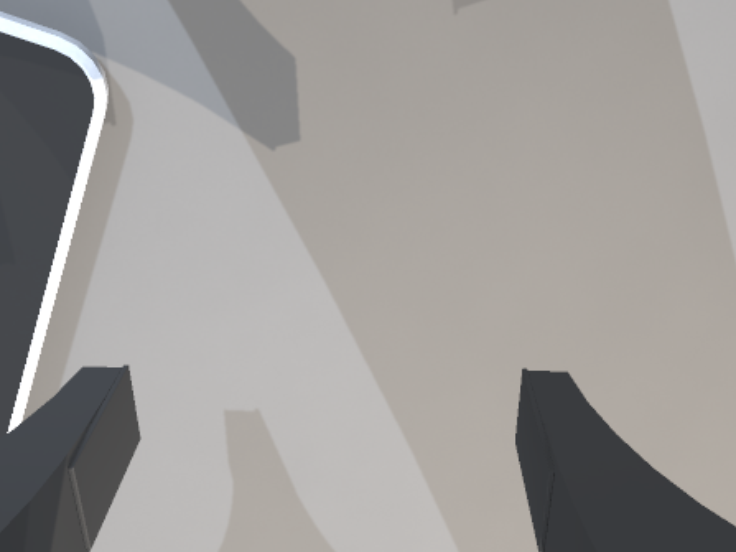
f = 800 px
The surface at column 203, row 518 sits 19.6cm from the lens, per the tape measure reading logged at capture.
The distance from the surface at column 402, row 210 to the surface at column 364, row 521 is 8.6cm.
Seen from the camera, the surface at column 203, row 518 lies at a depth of 19.6cm.
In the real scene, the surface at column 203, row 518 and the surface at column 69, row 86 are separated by 10.8cm, point to point.
